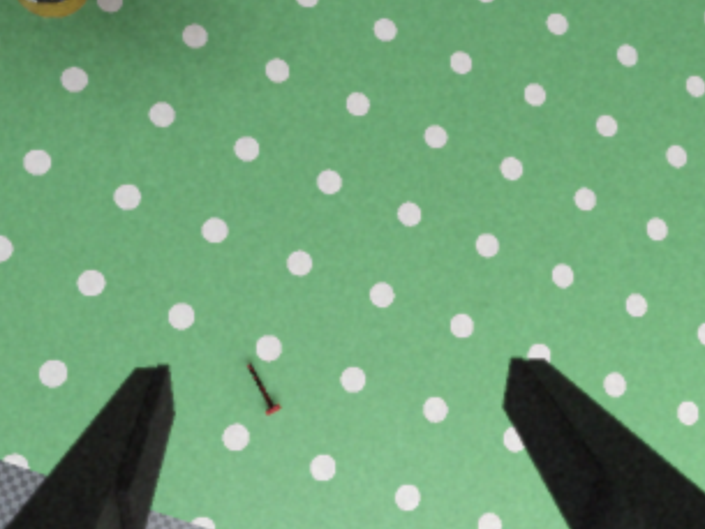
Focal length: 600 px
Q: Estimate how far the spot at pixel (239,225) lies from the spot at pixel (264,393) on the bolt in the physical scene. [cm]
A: 10.1
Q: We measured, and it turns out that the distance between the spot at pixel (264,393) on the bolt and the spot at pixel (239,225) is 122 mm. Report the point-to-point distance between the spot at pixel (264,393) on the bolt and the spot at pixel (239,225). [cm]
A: 12.2
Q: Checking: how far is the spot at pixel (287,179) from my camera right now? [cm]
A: 44.1
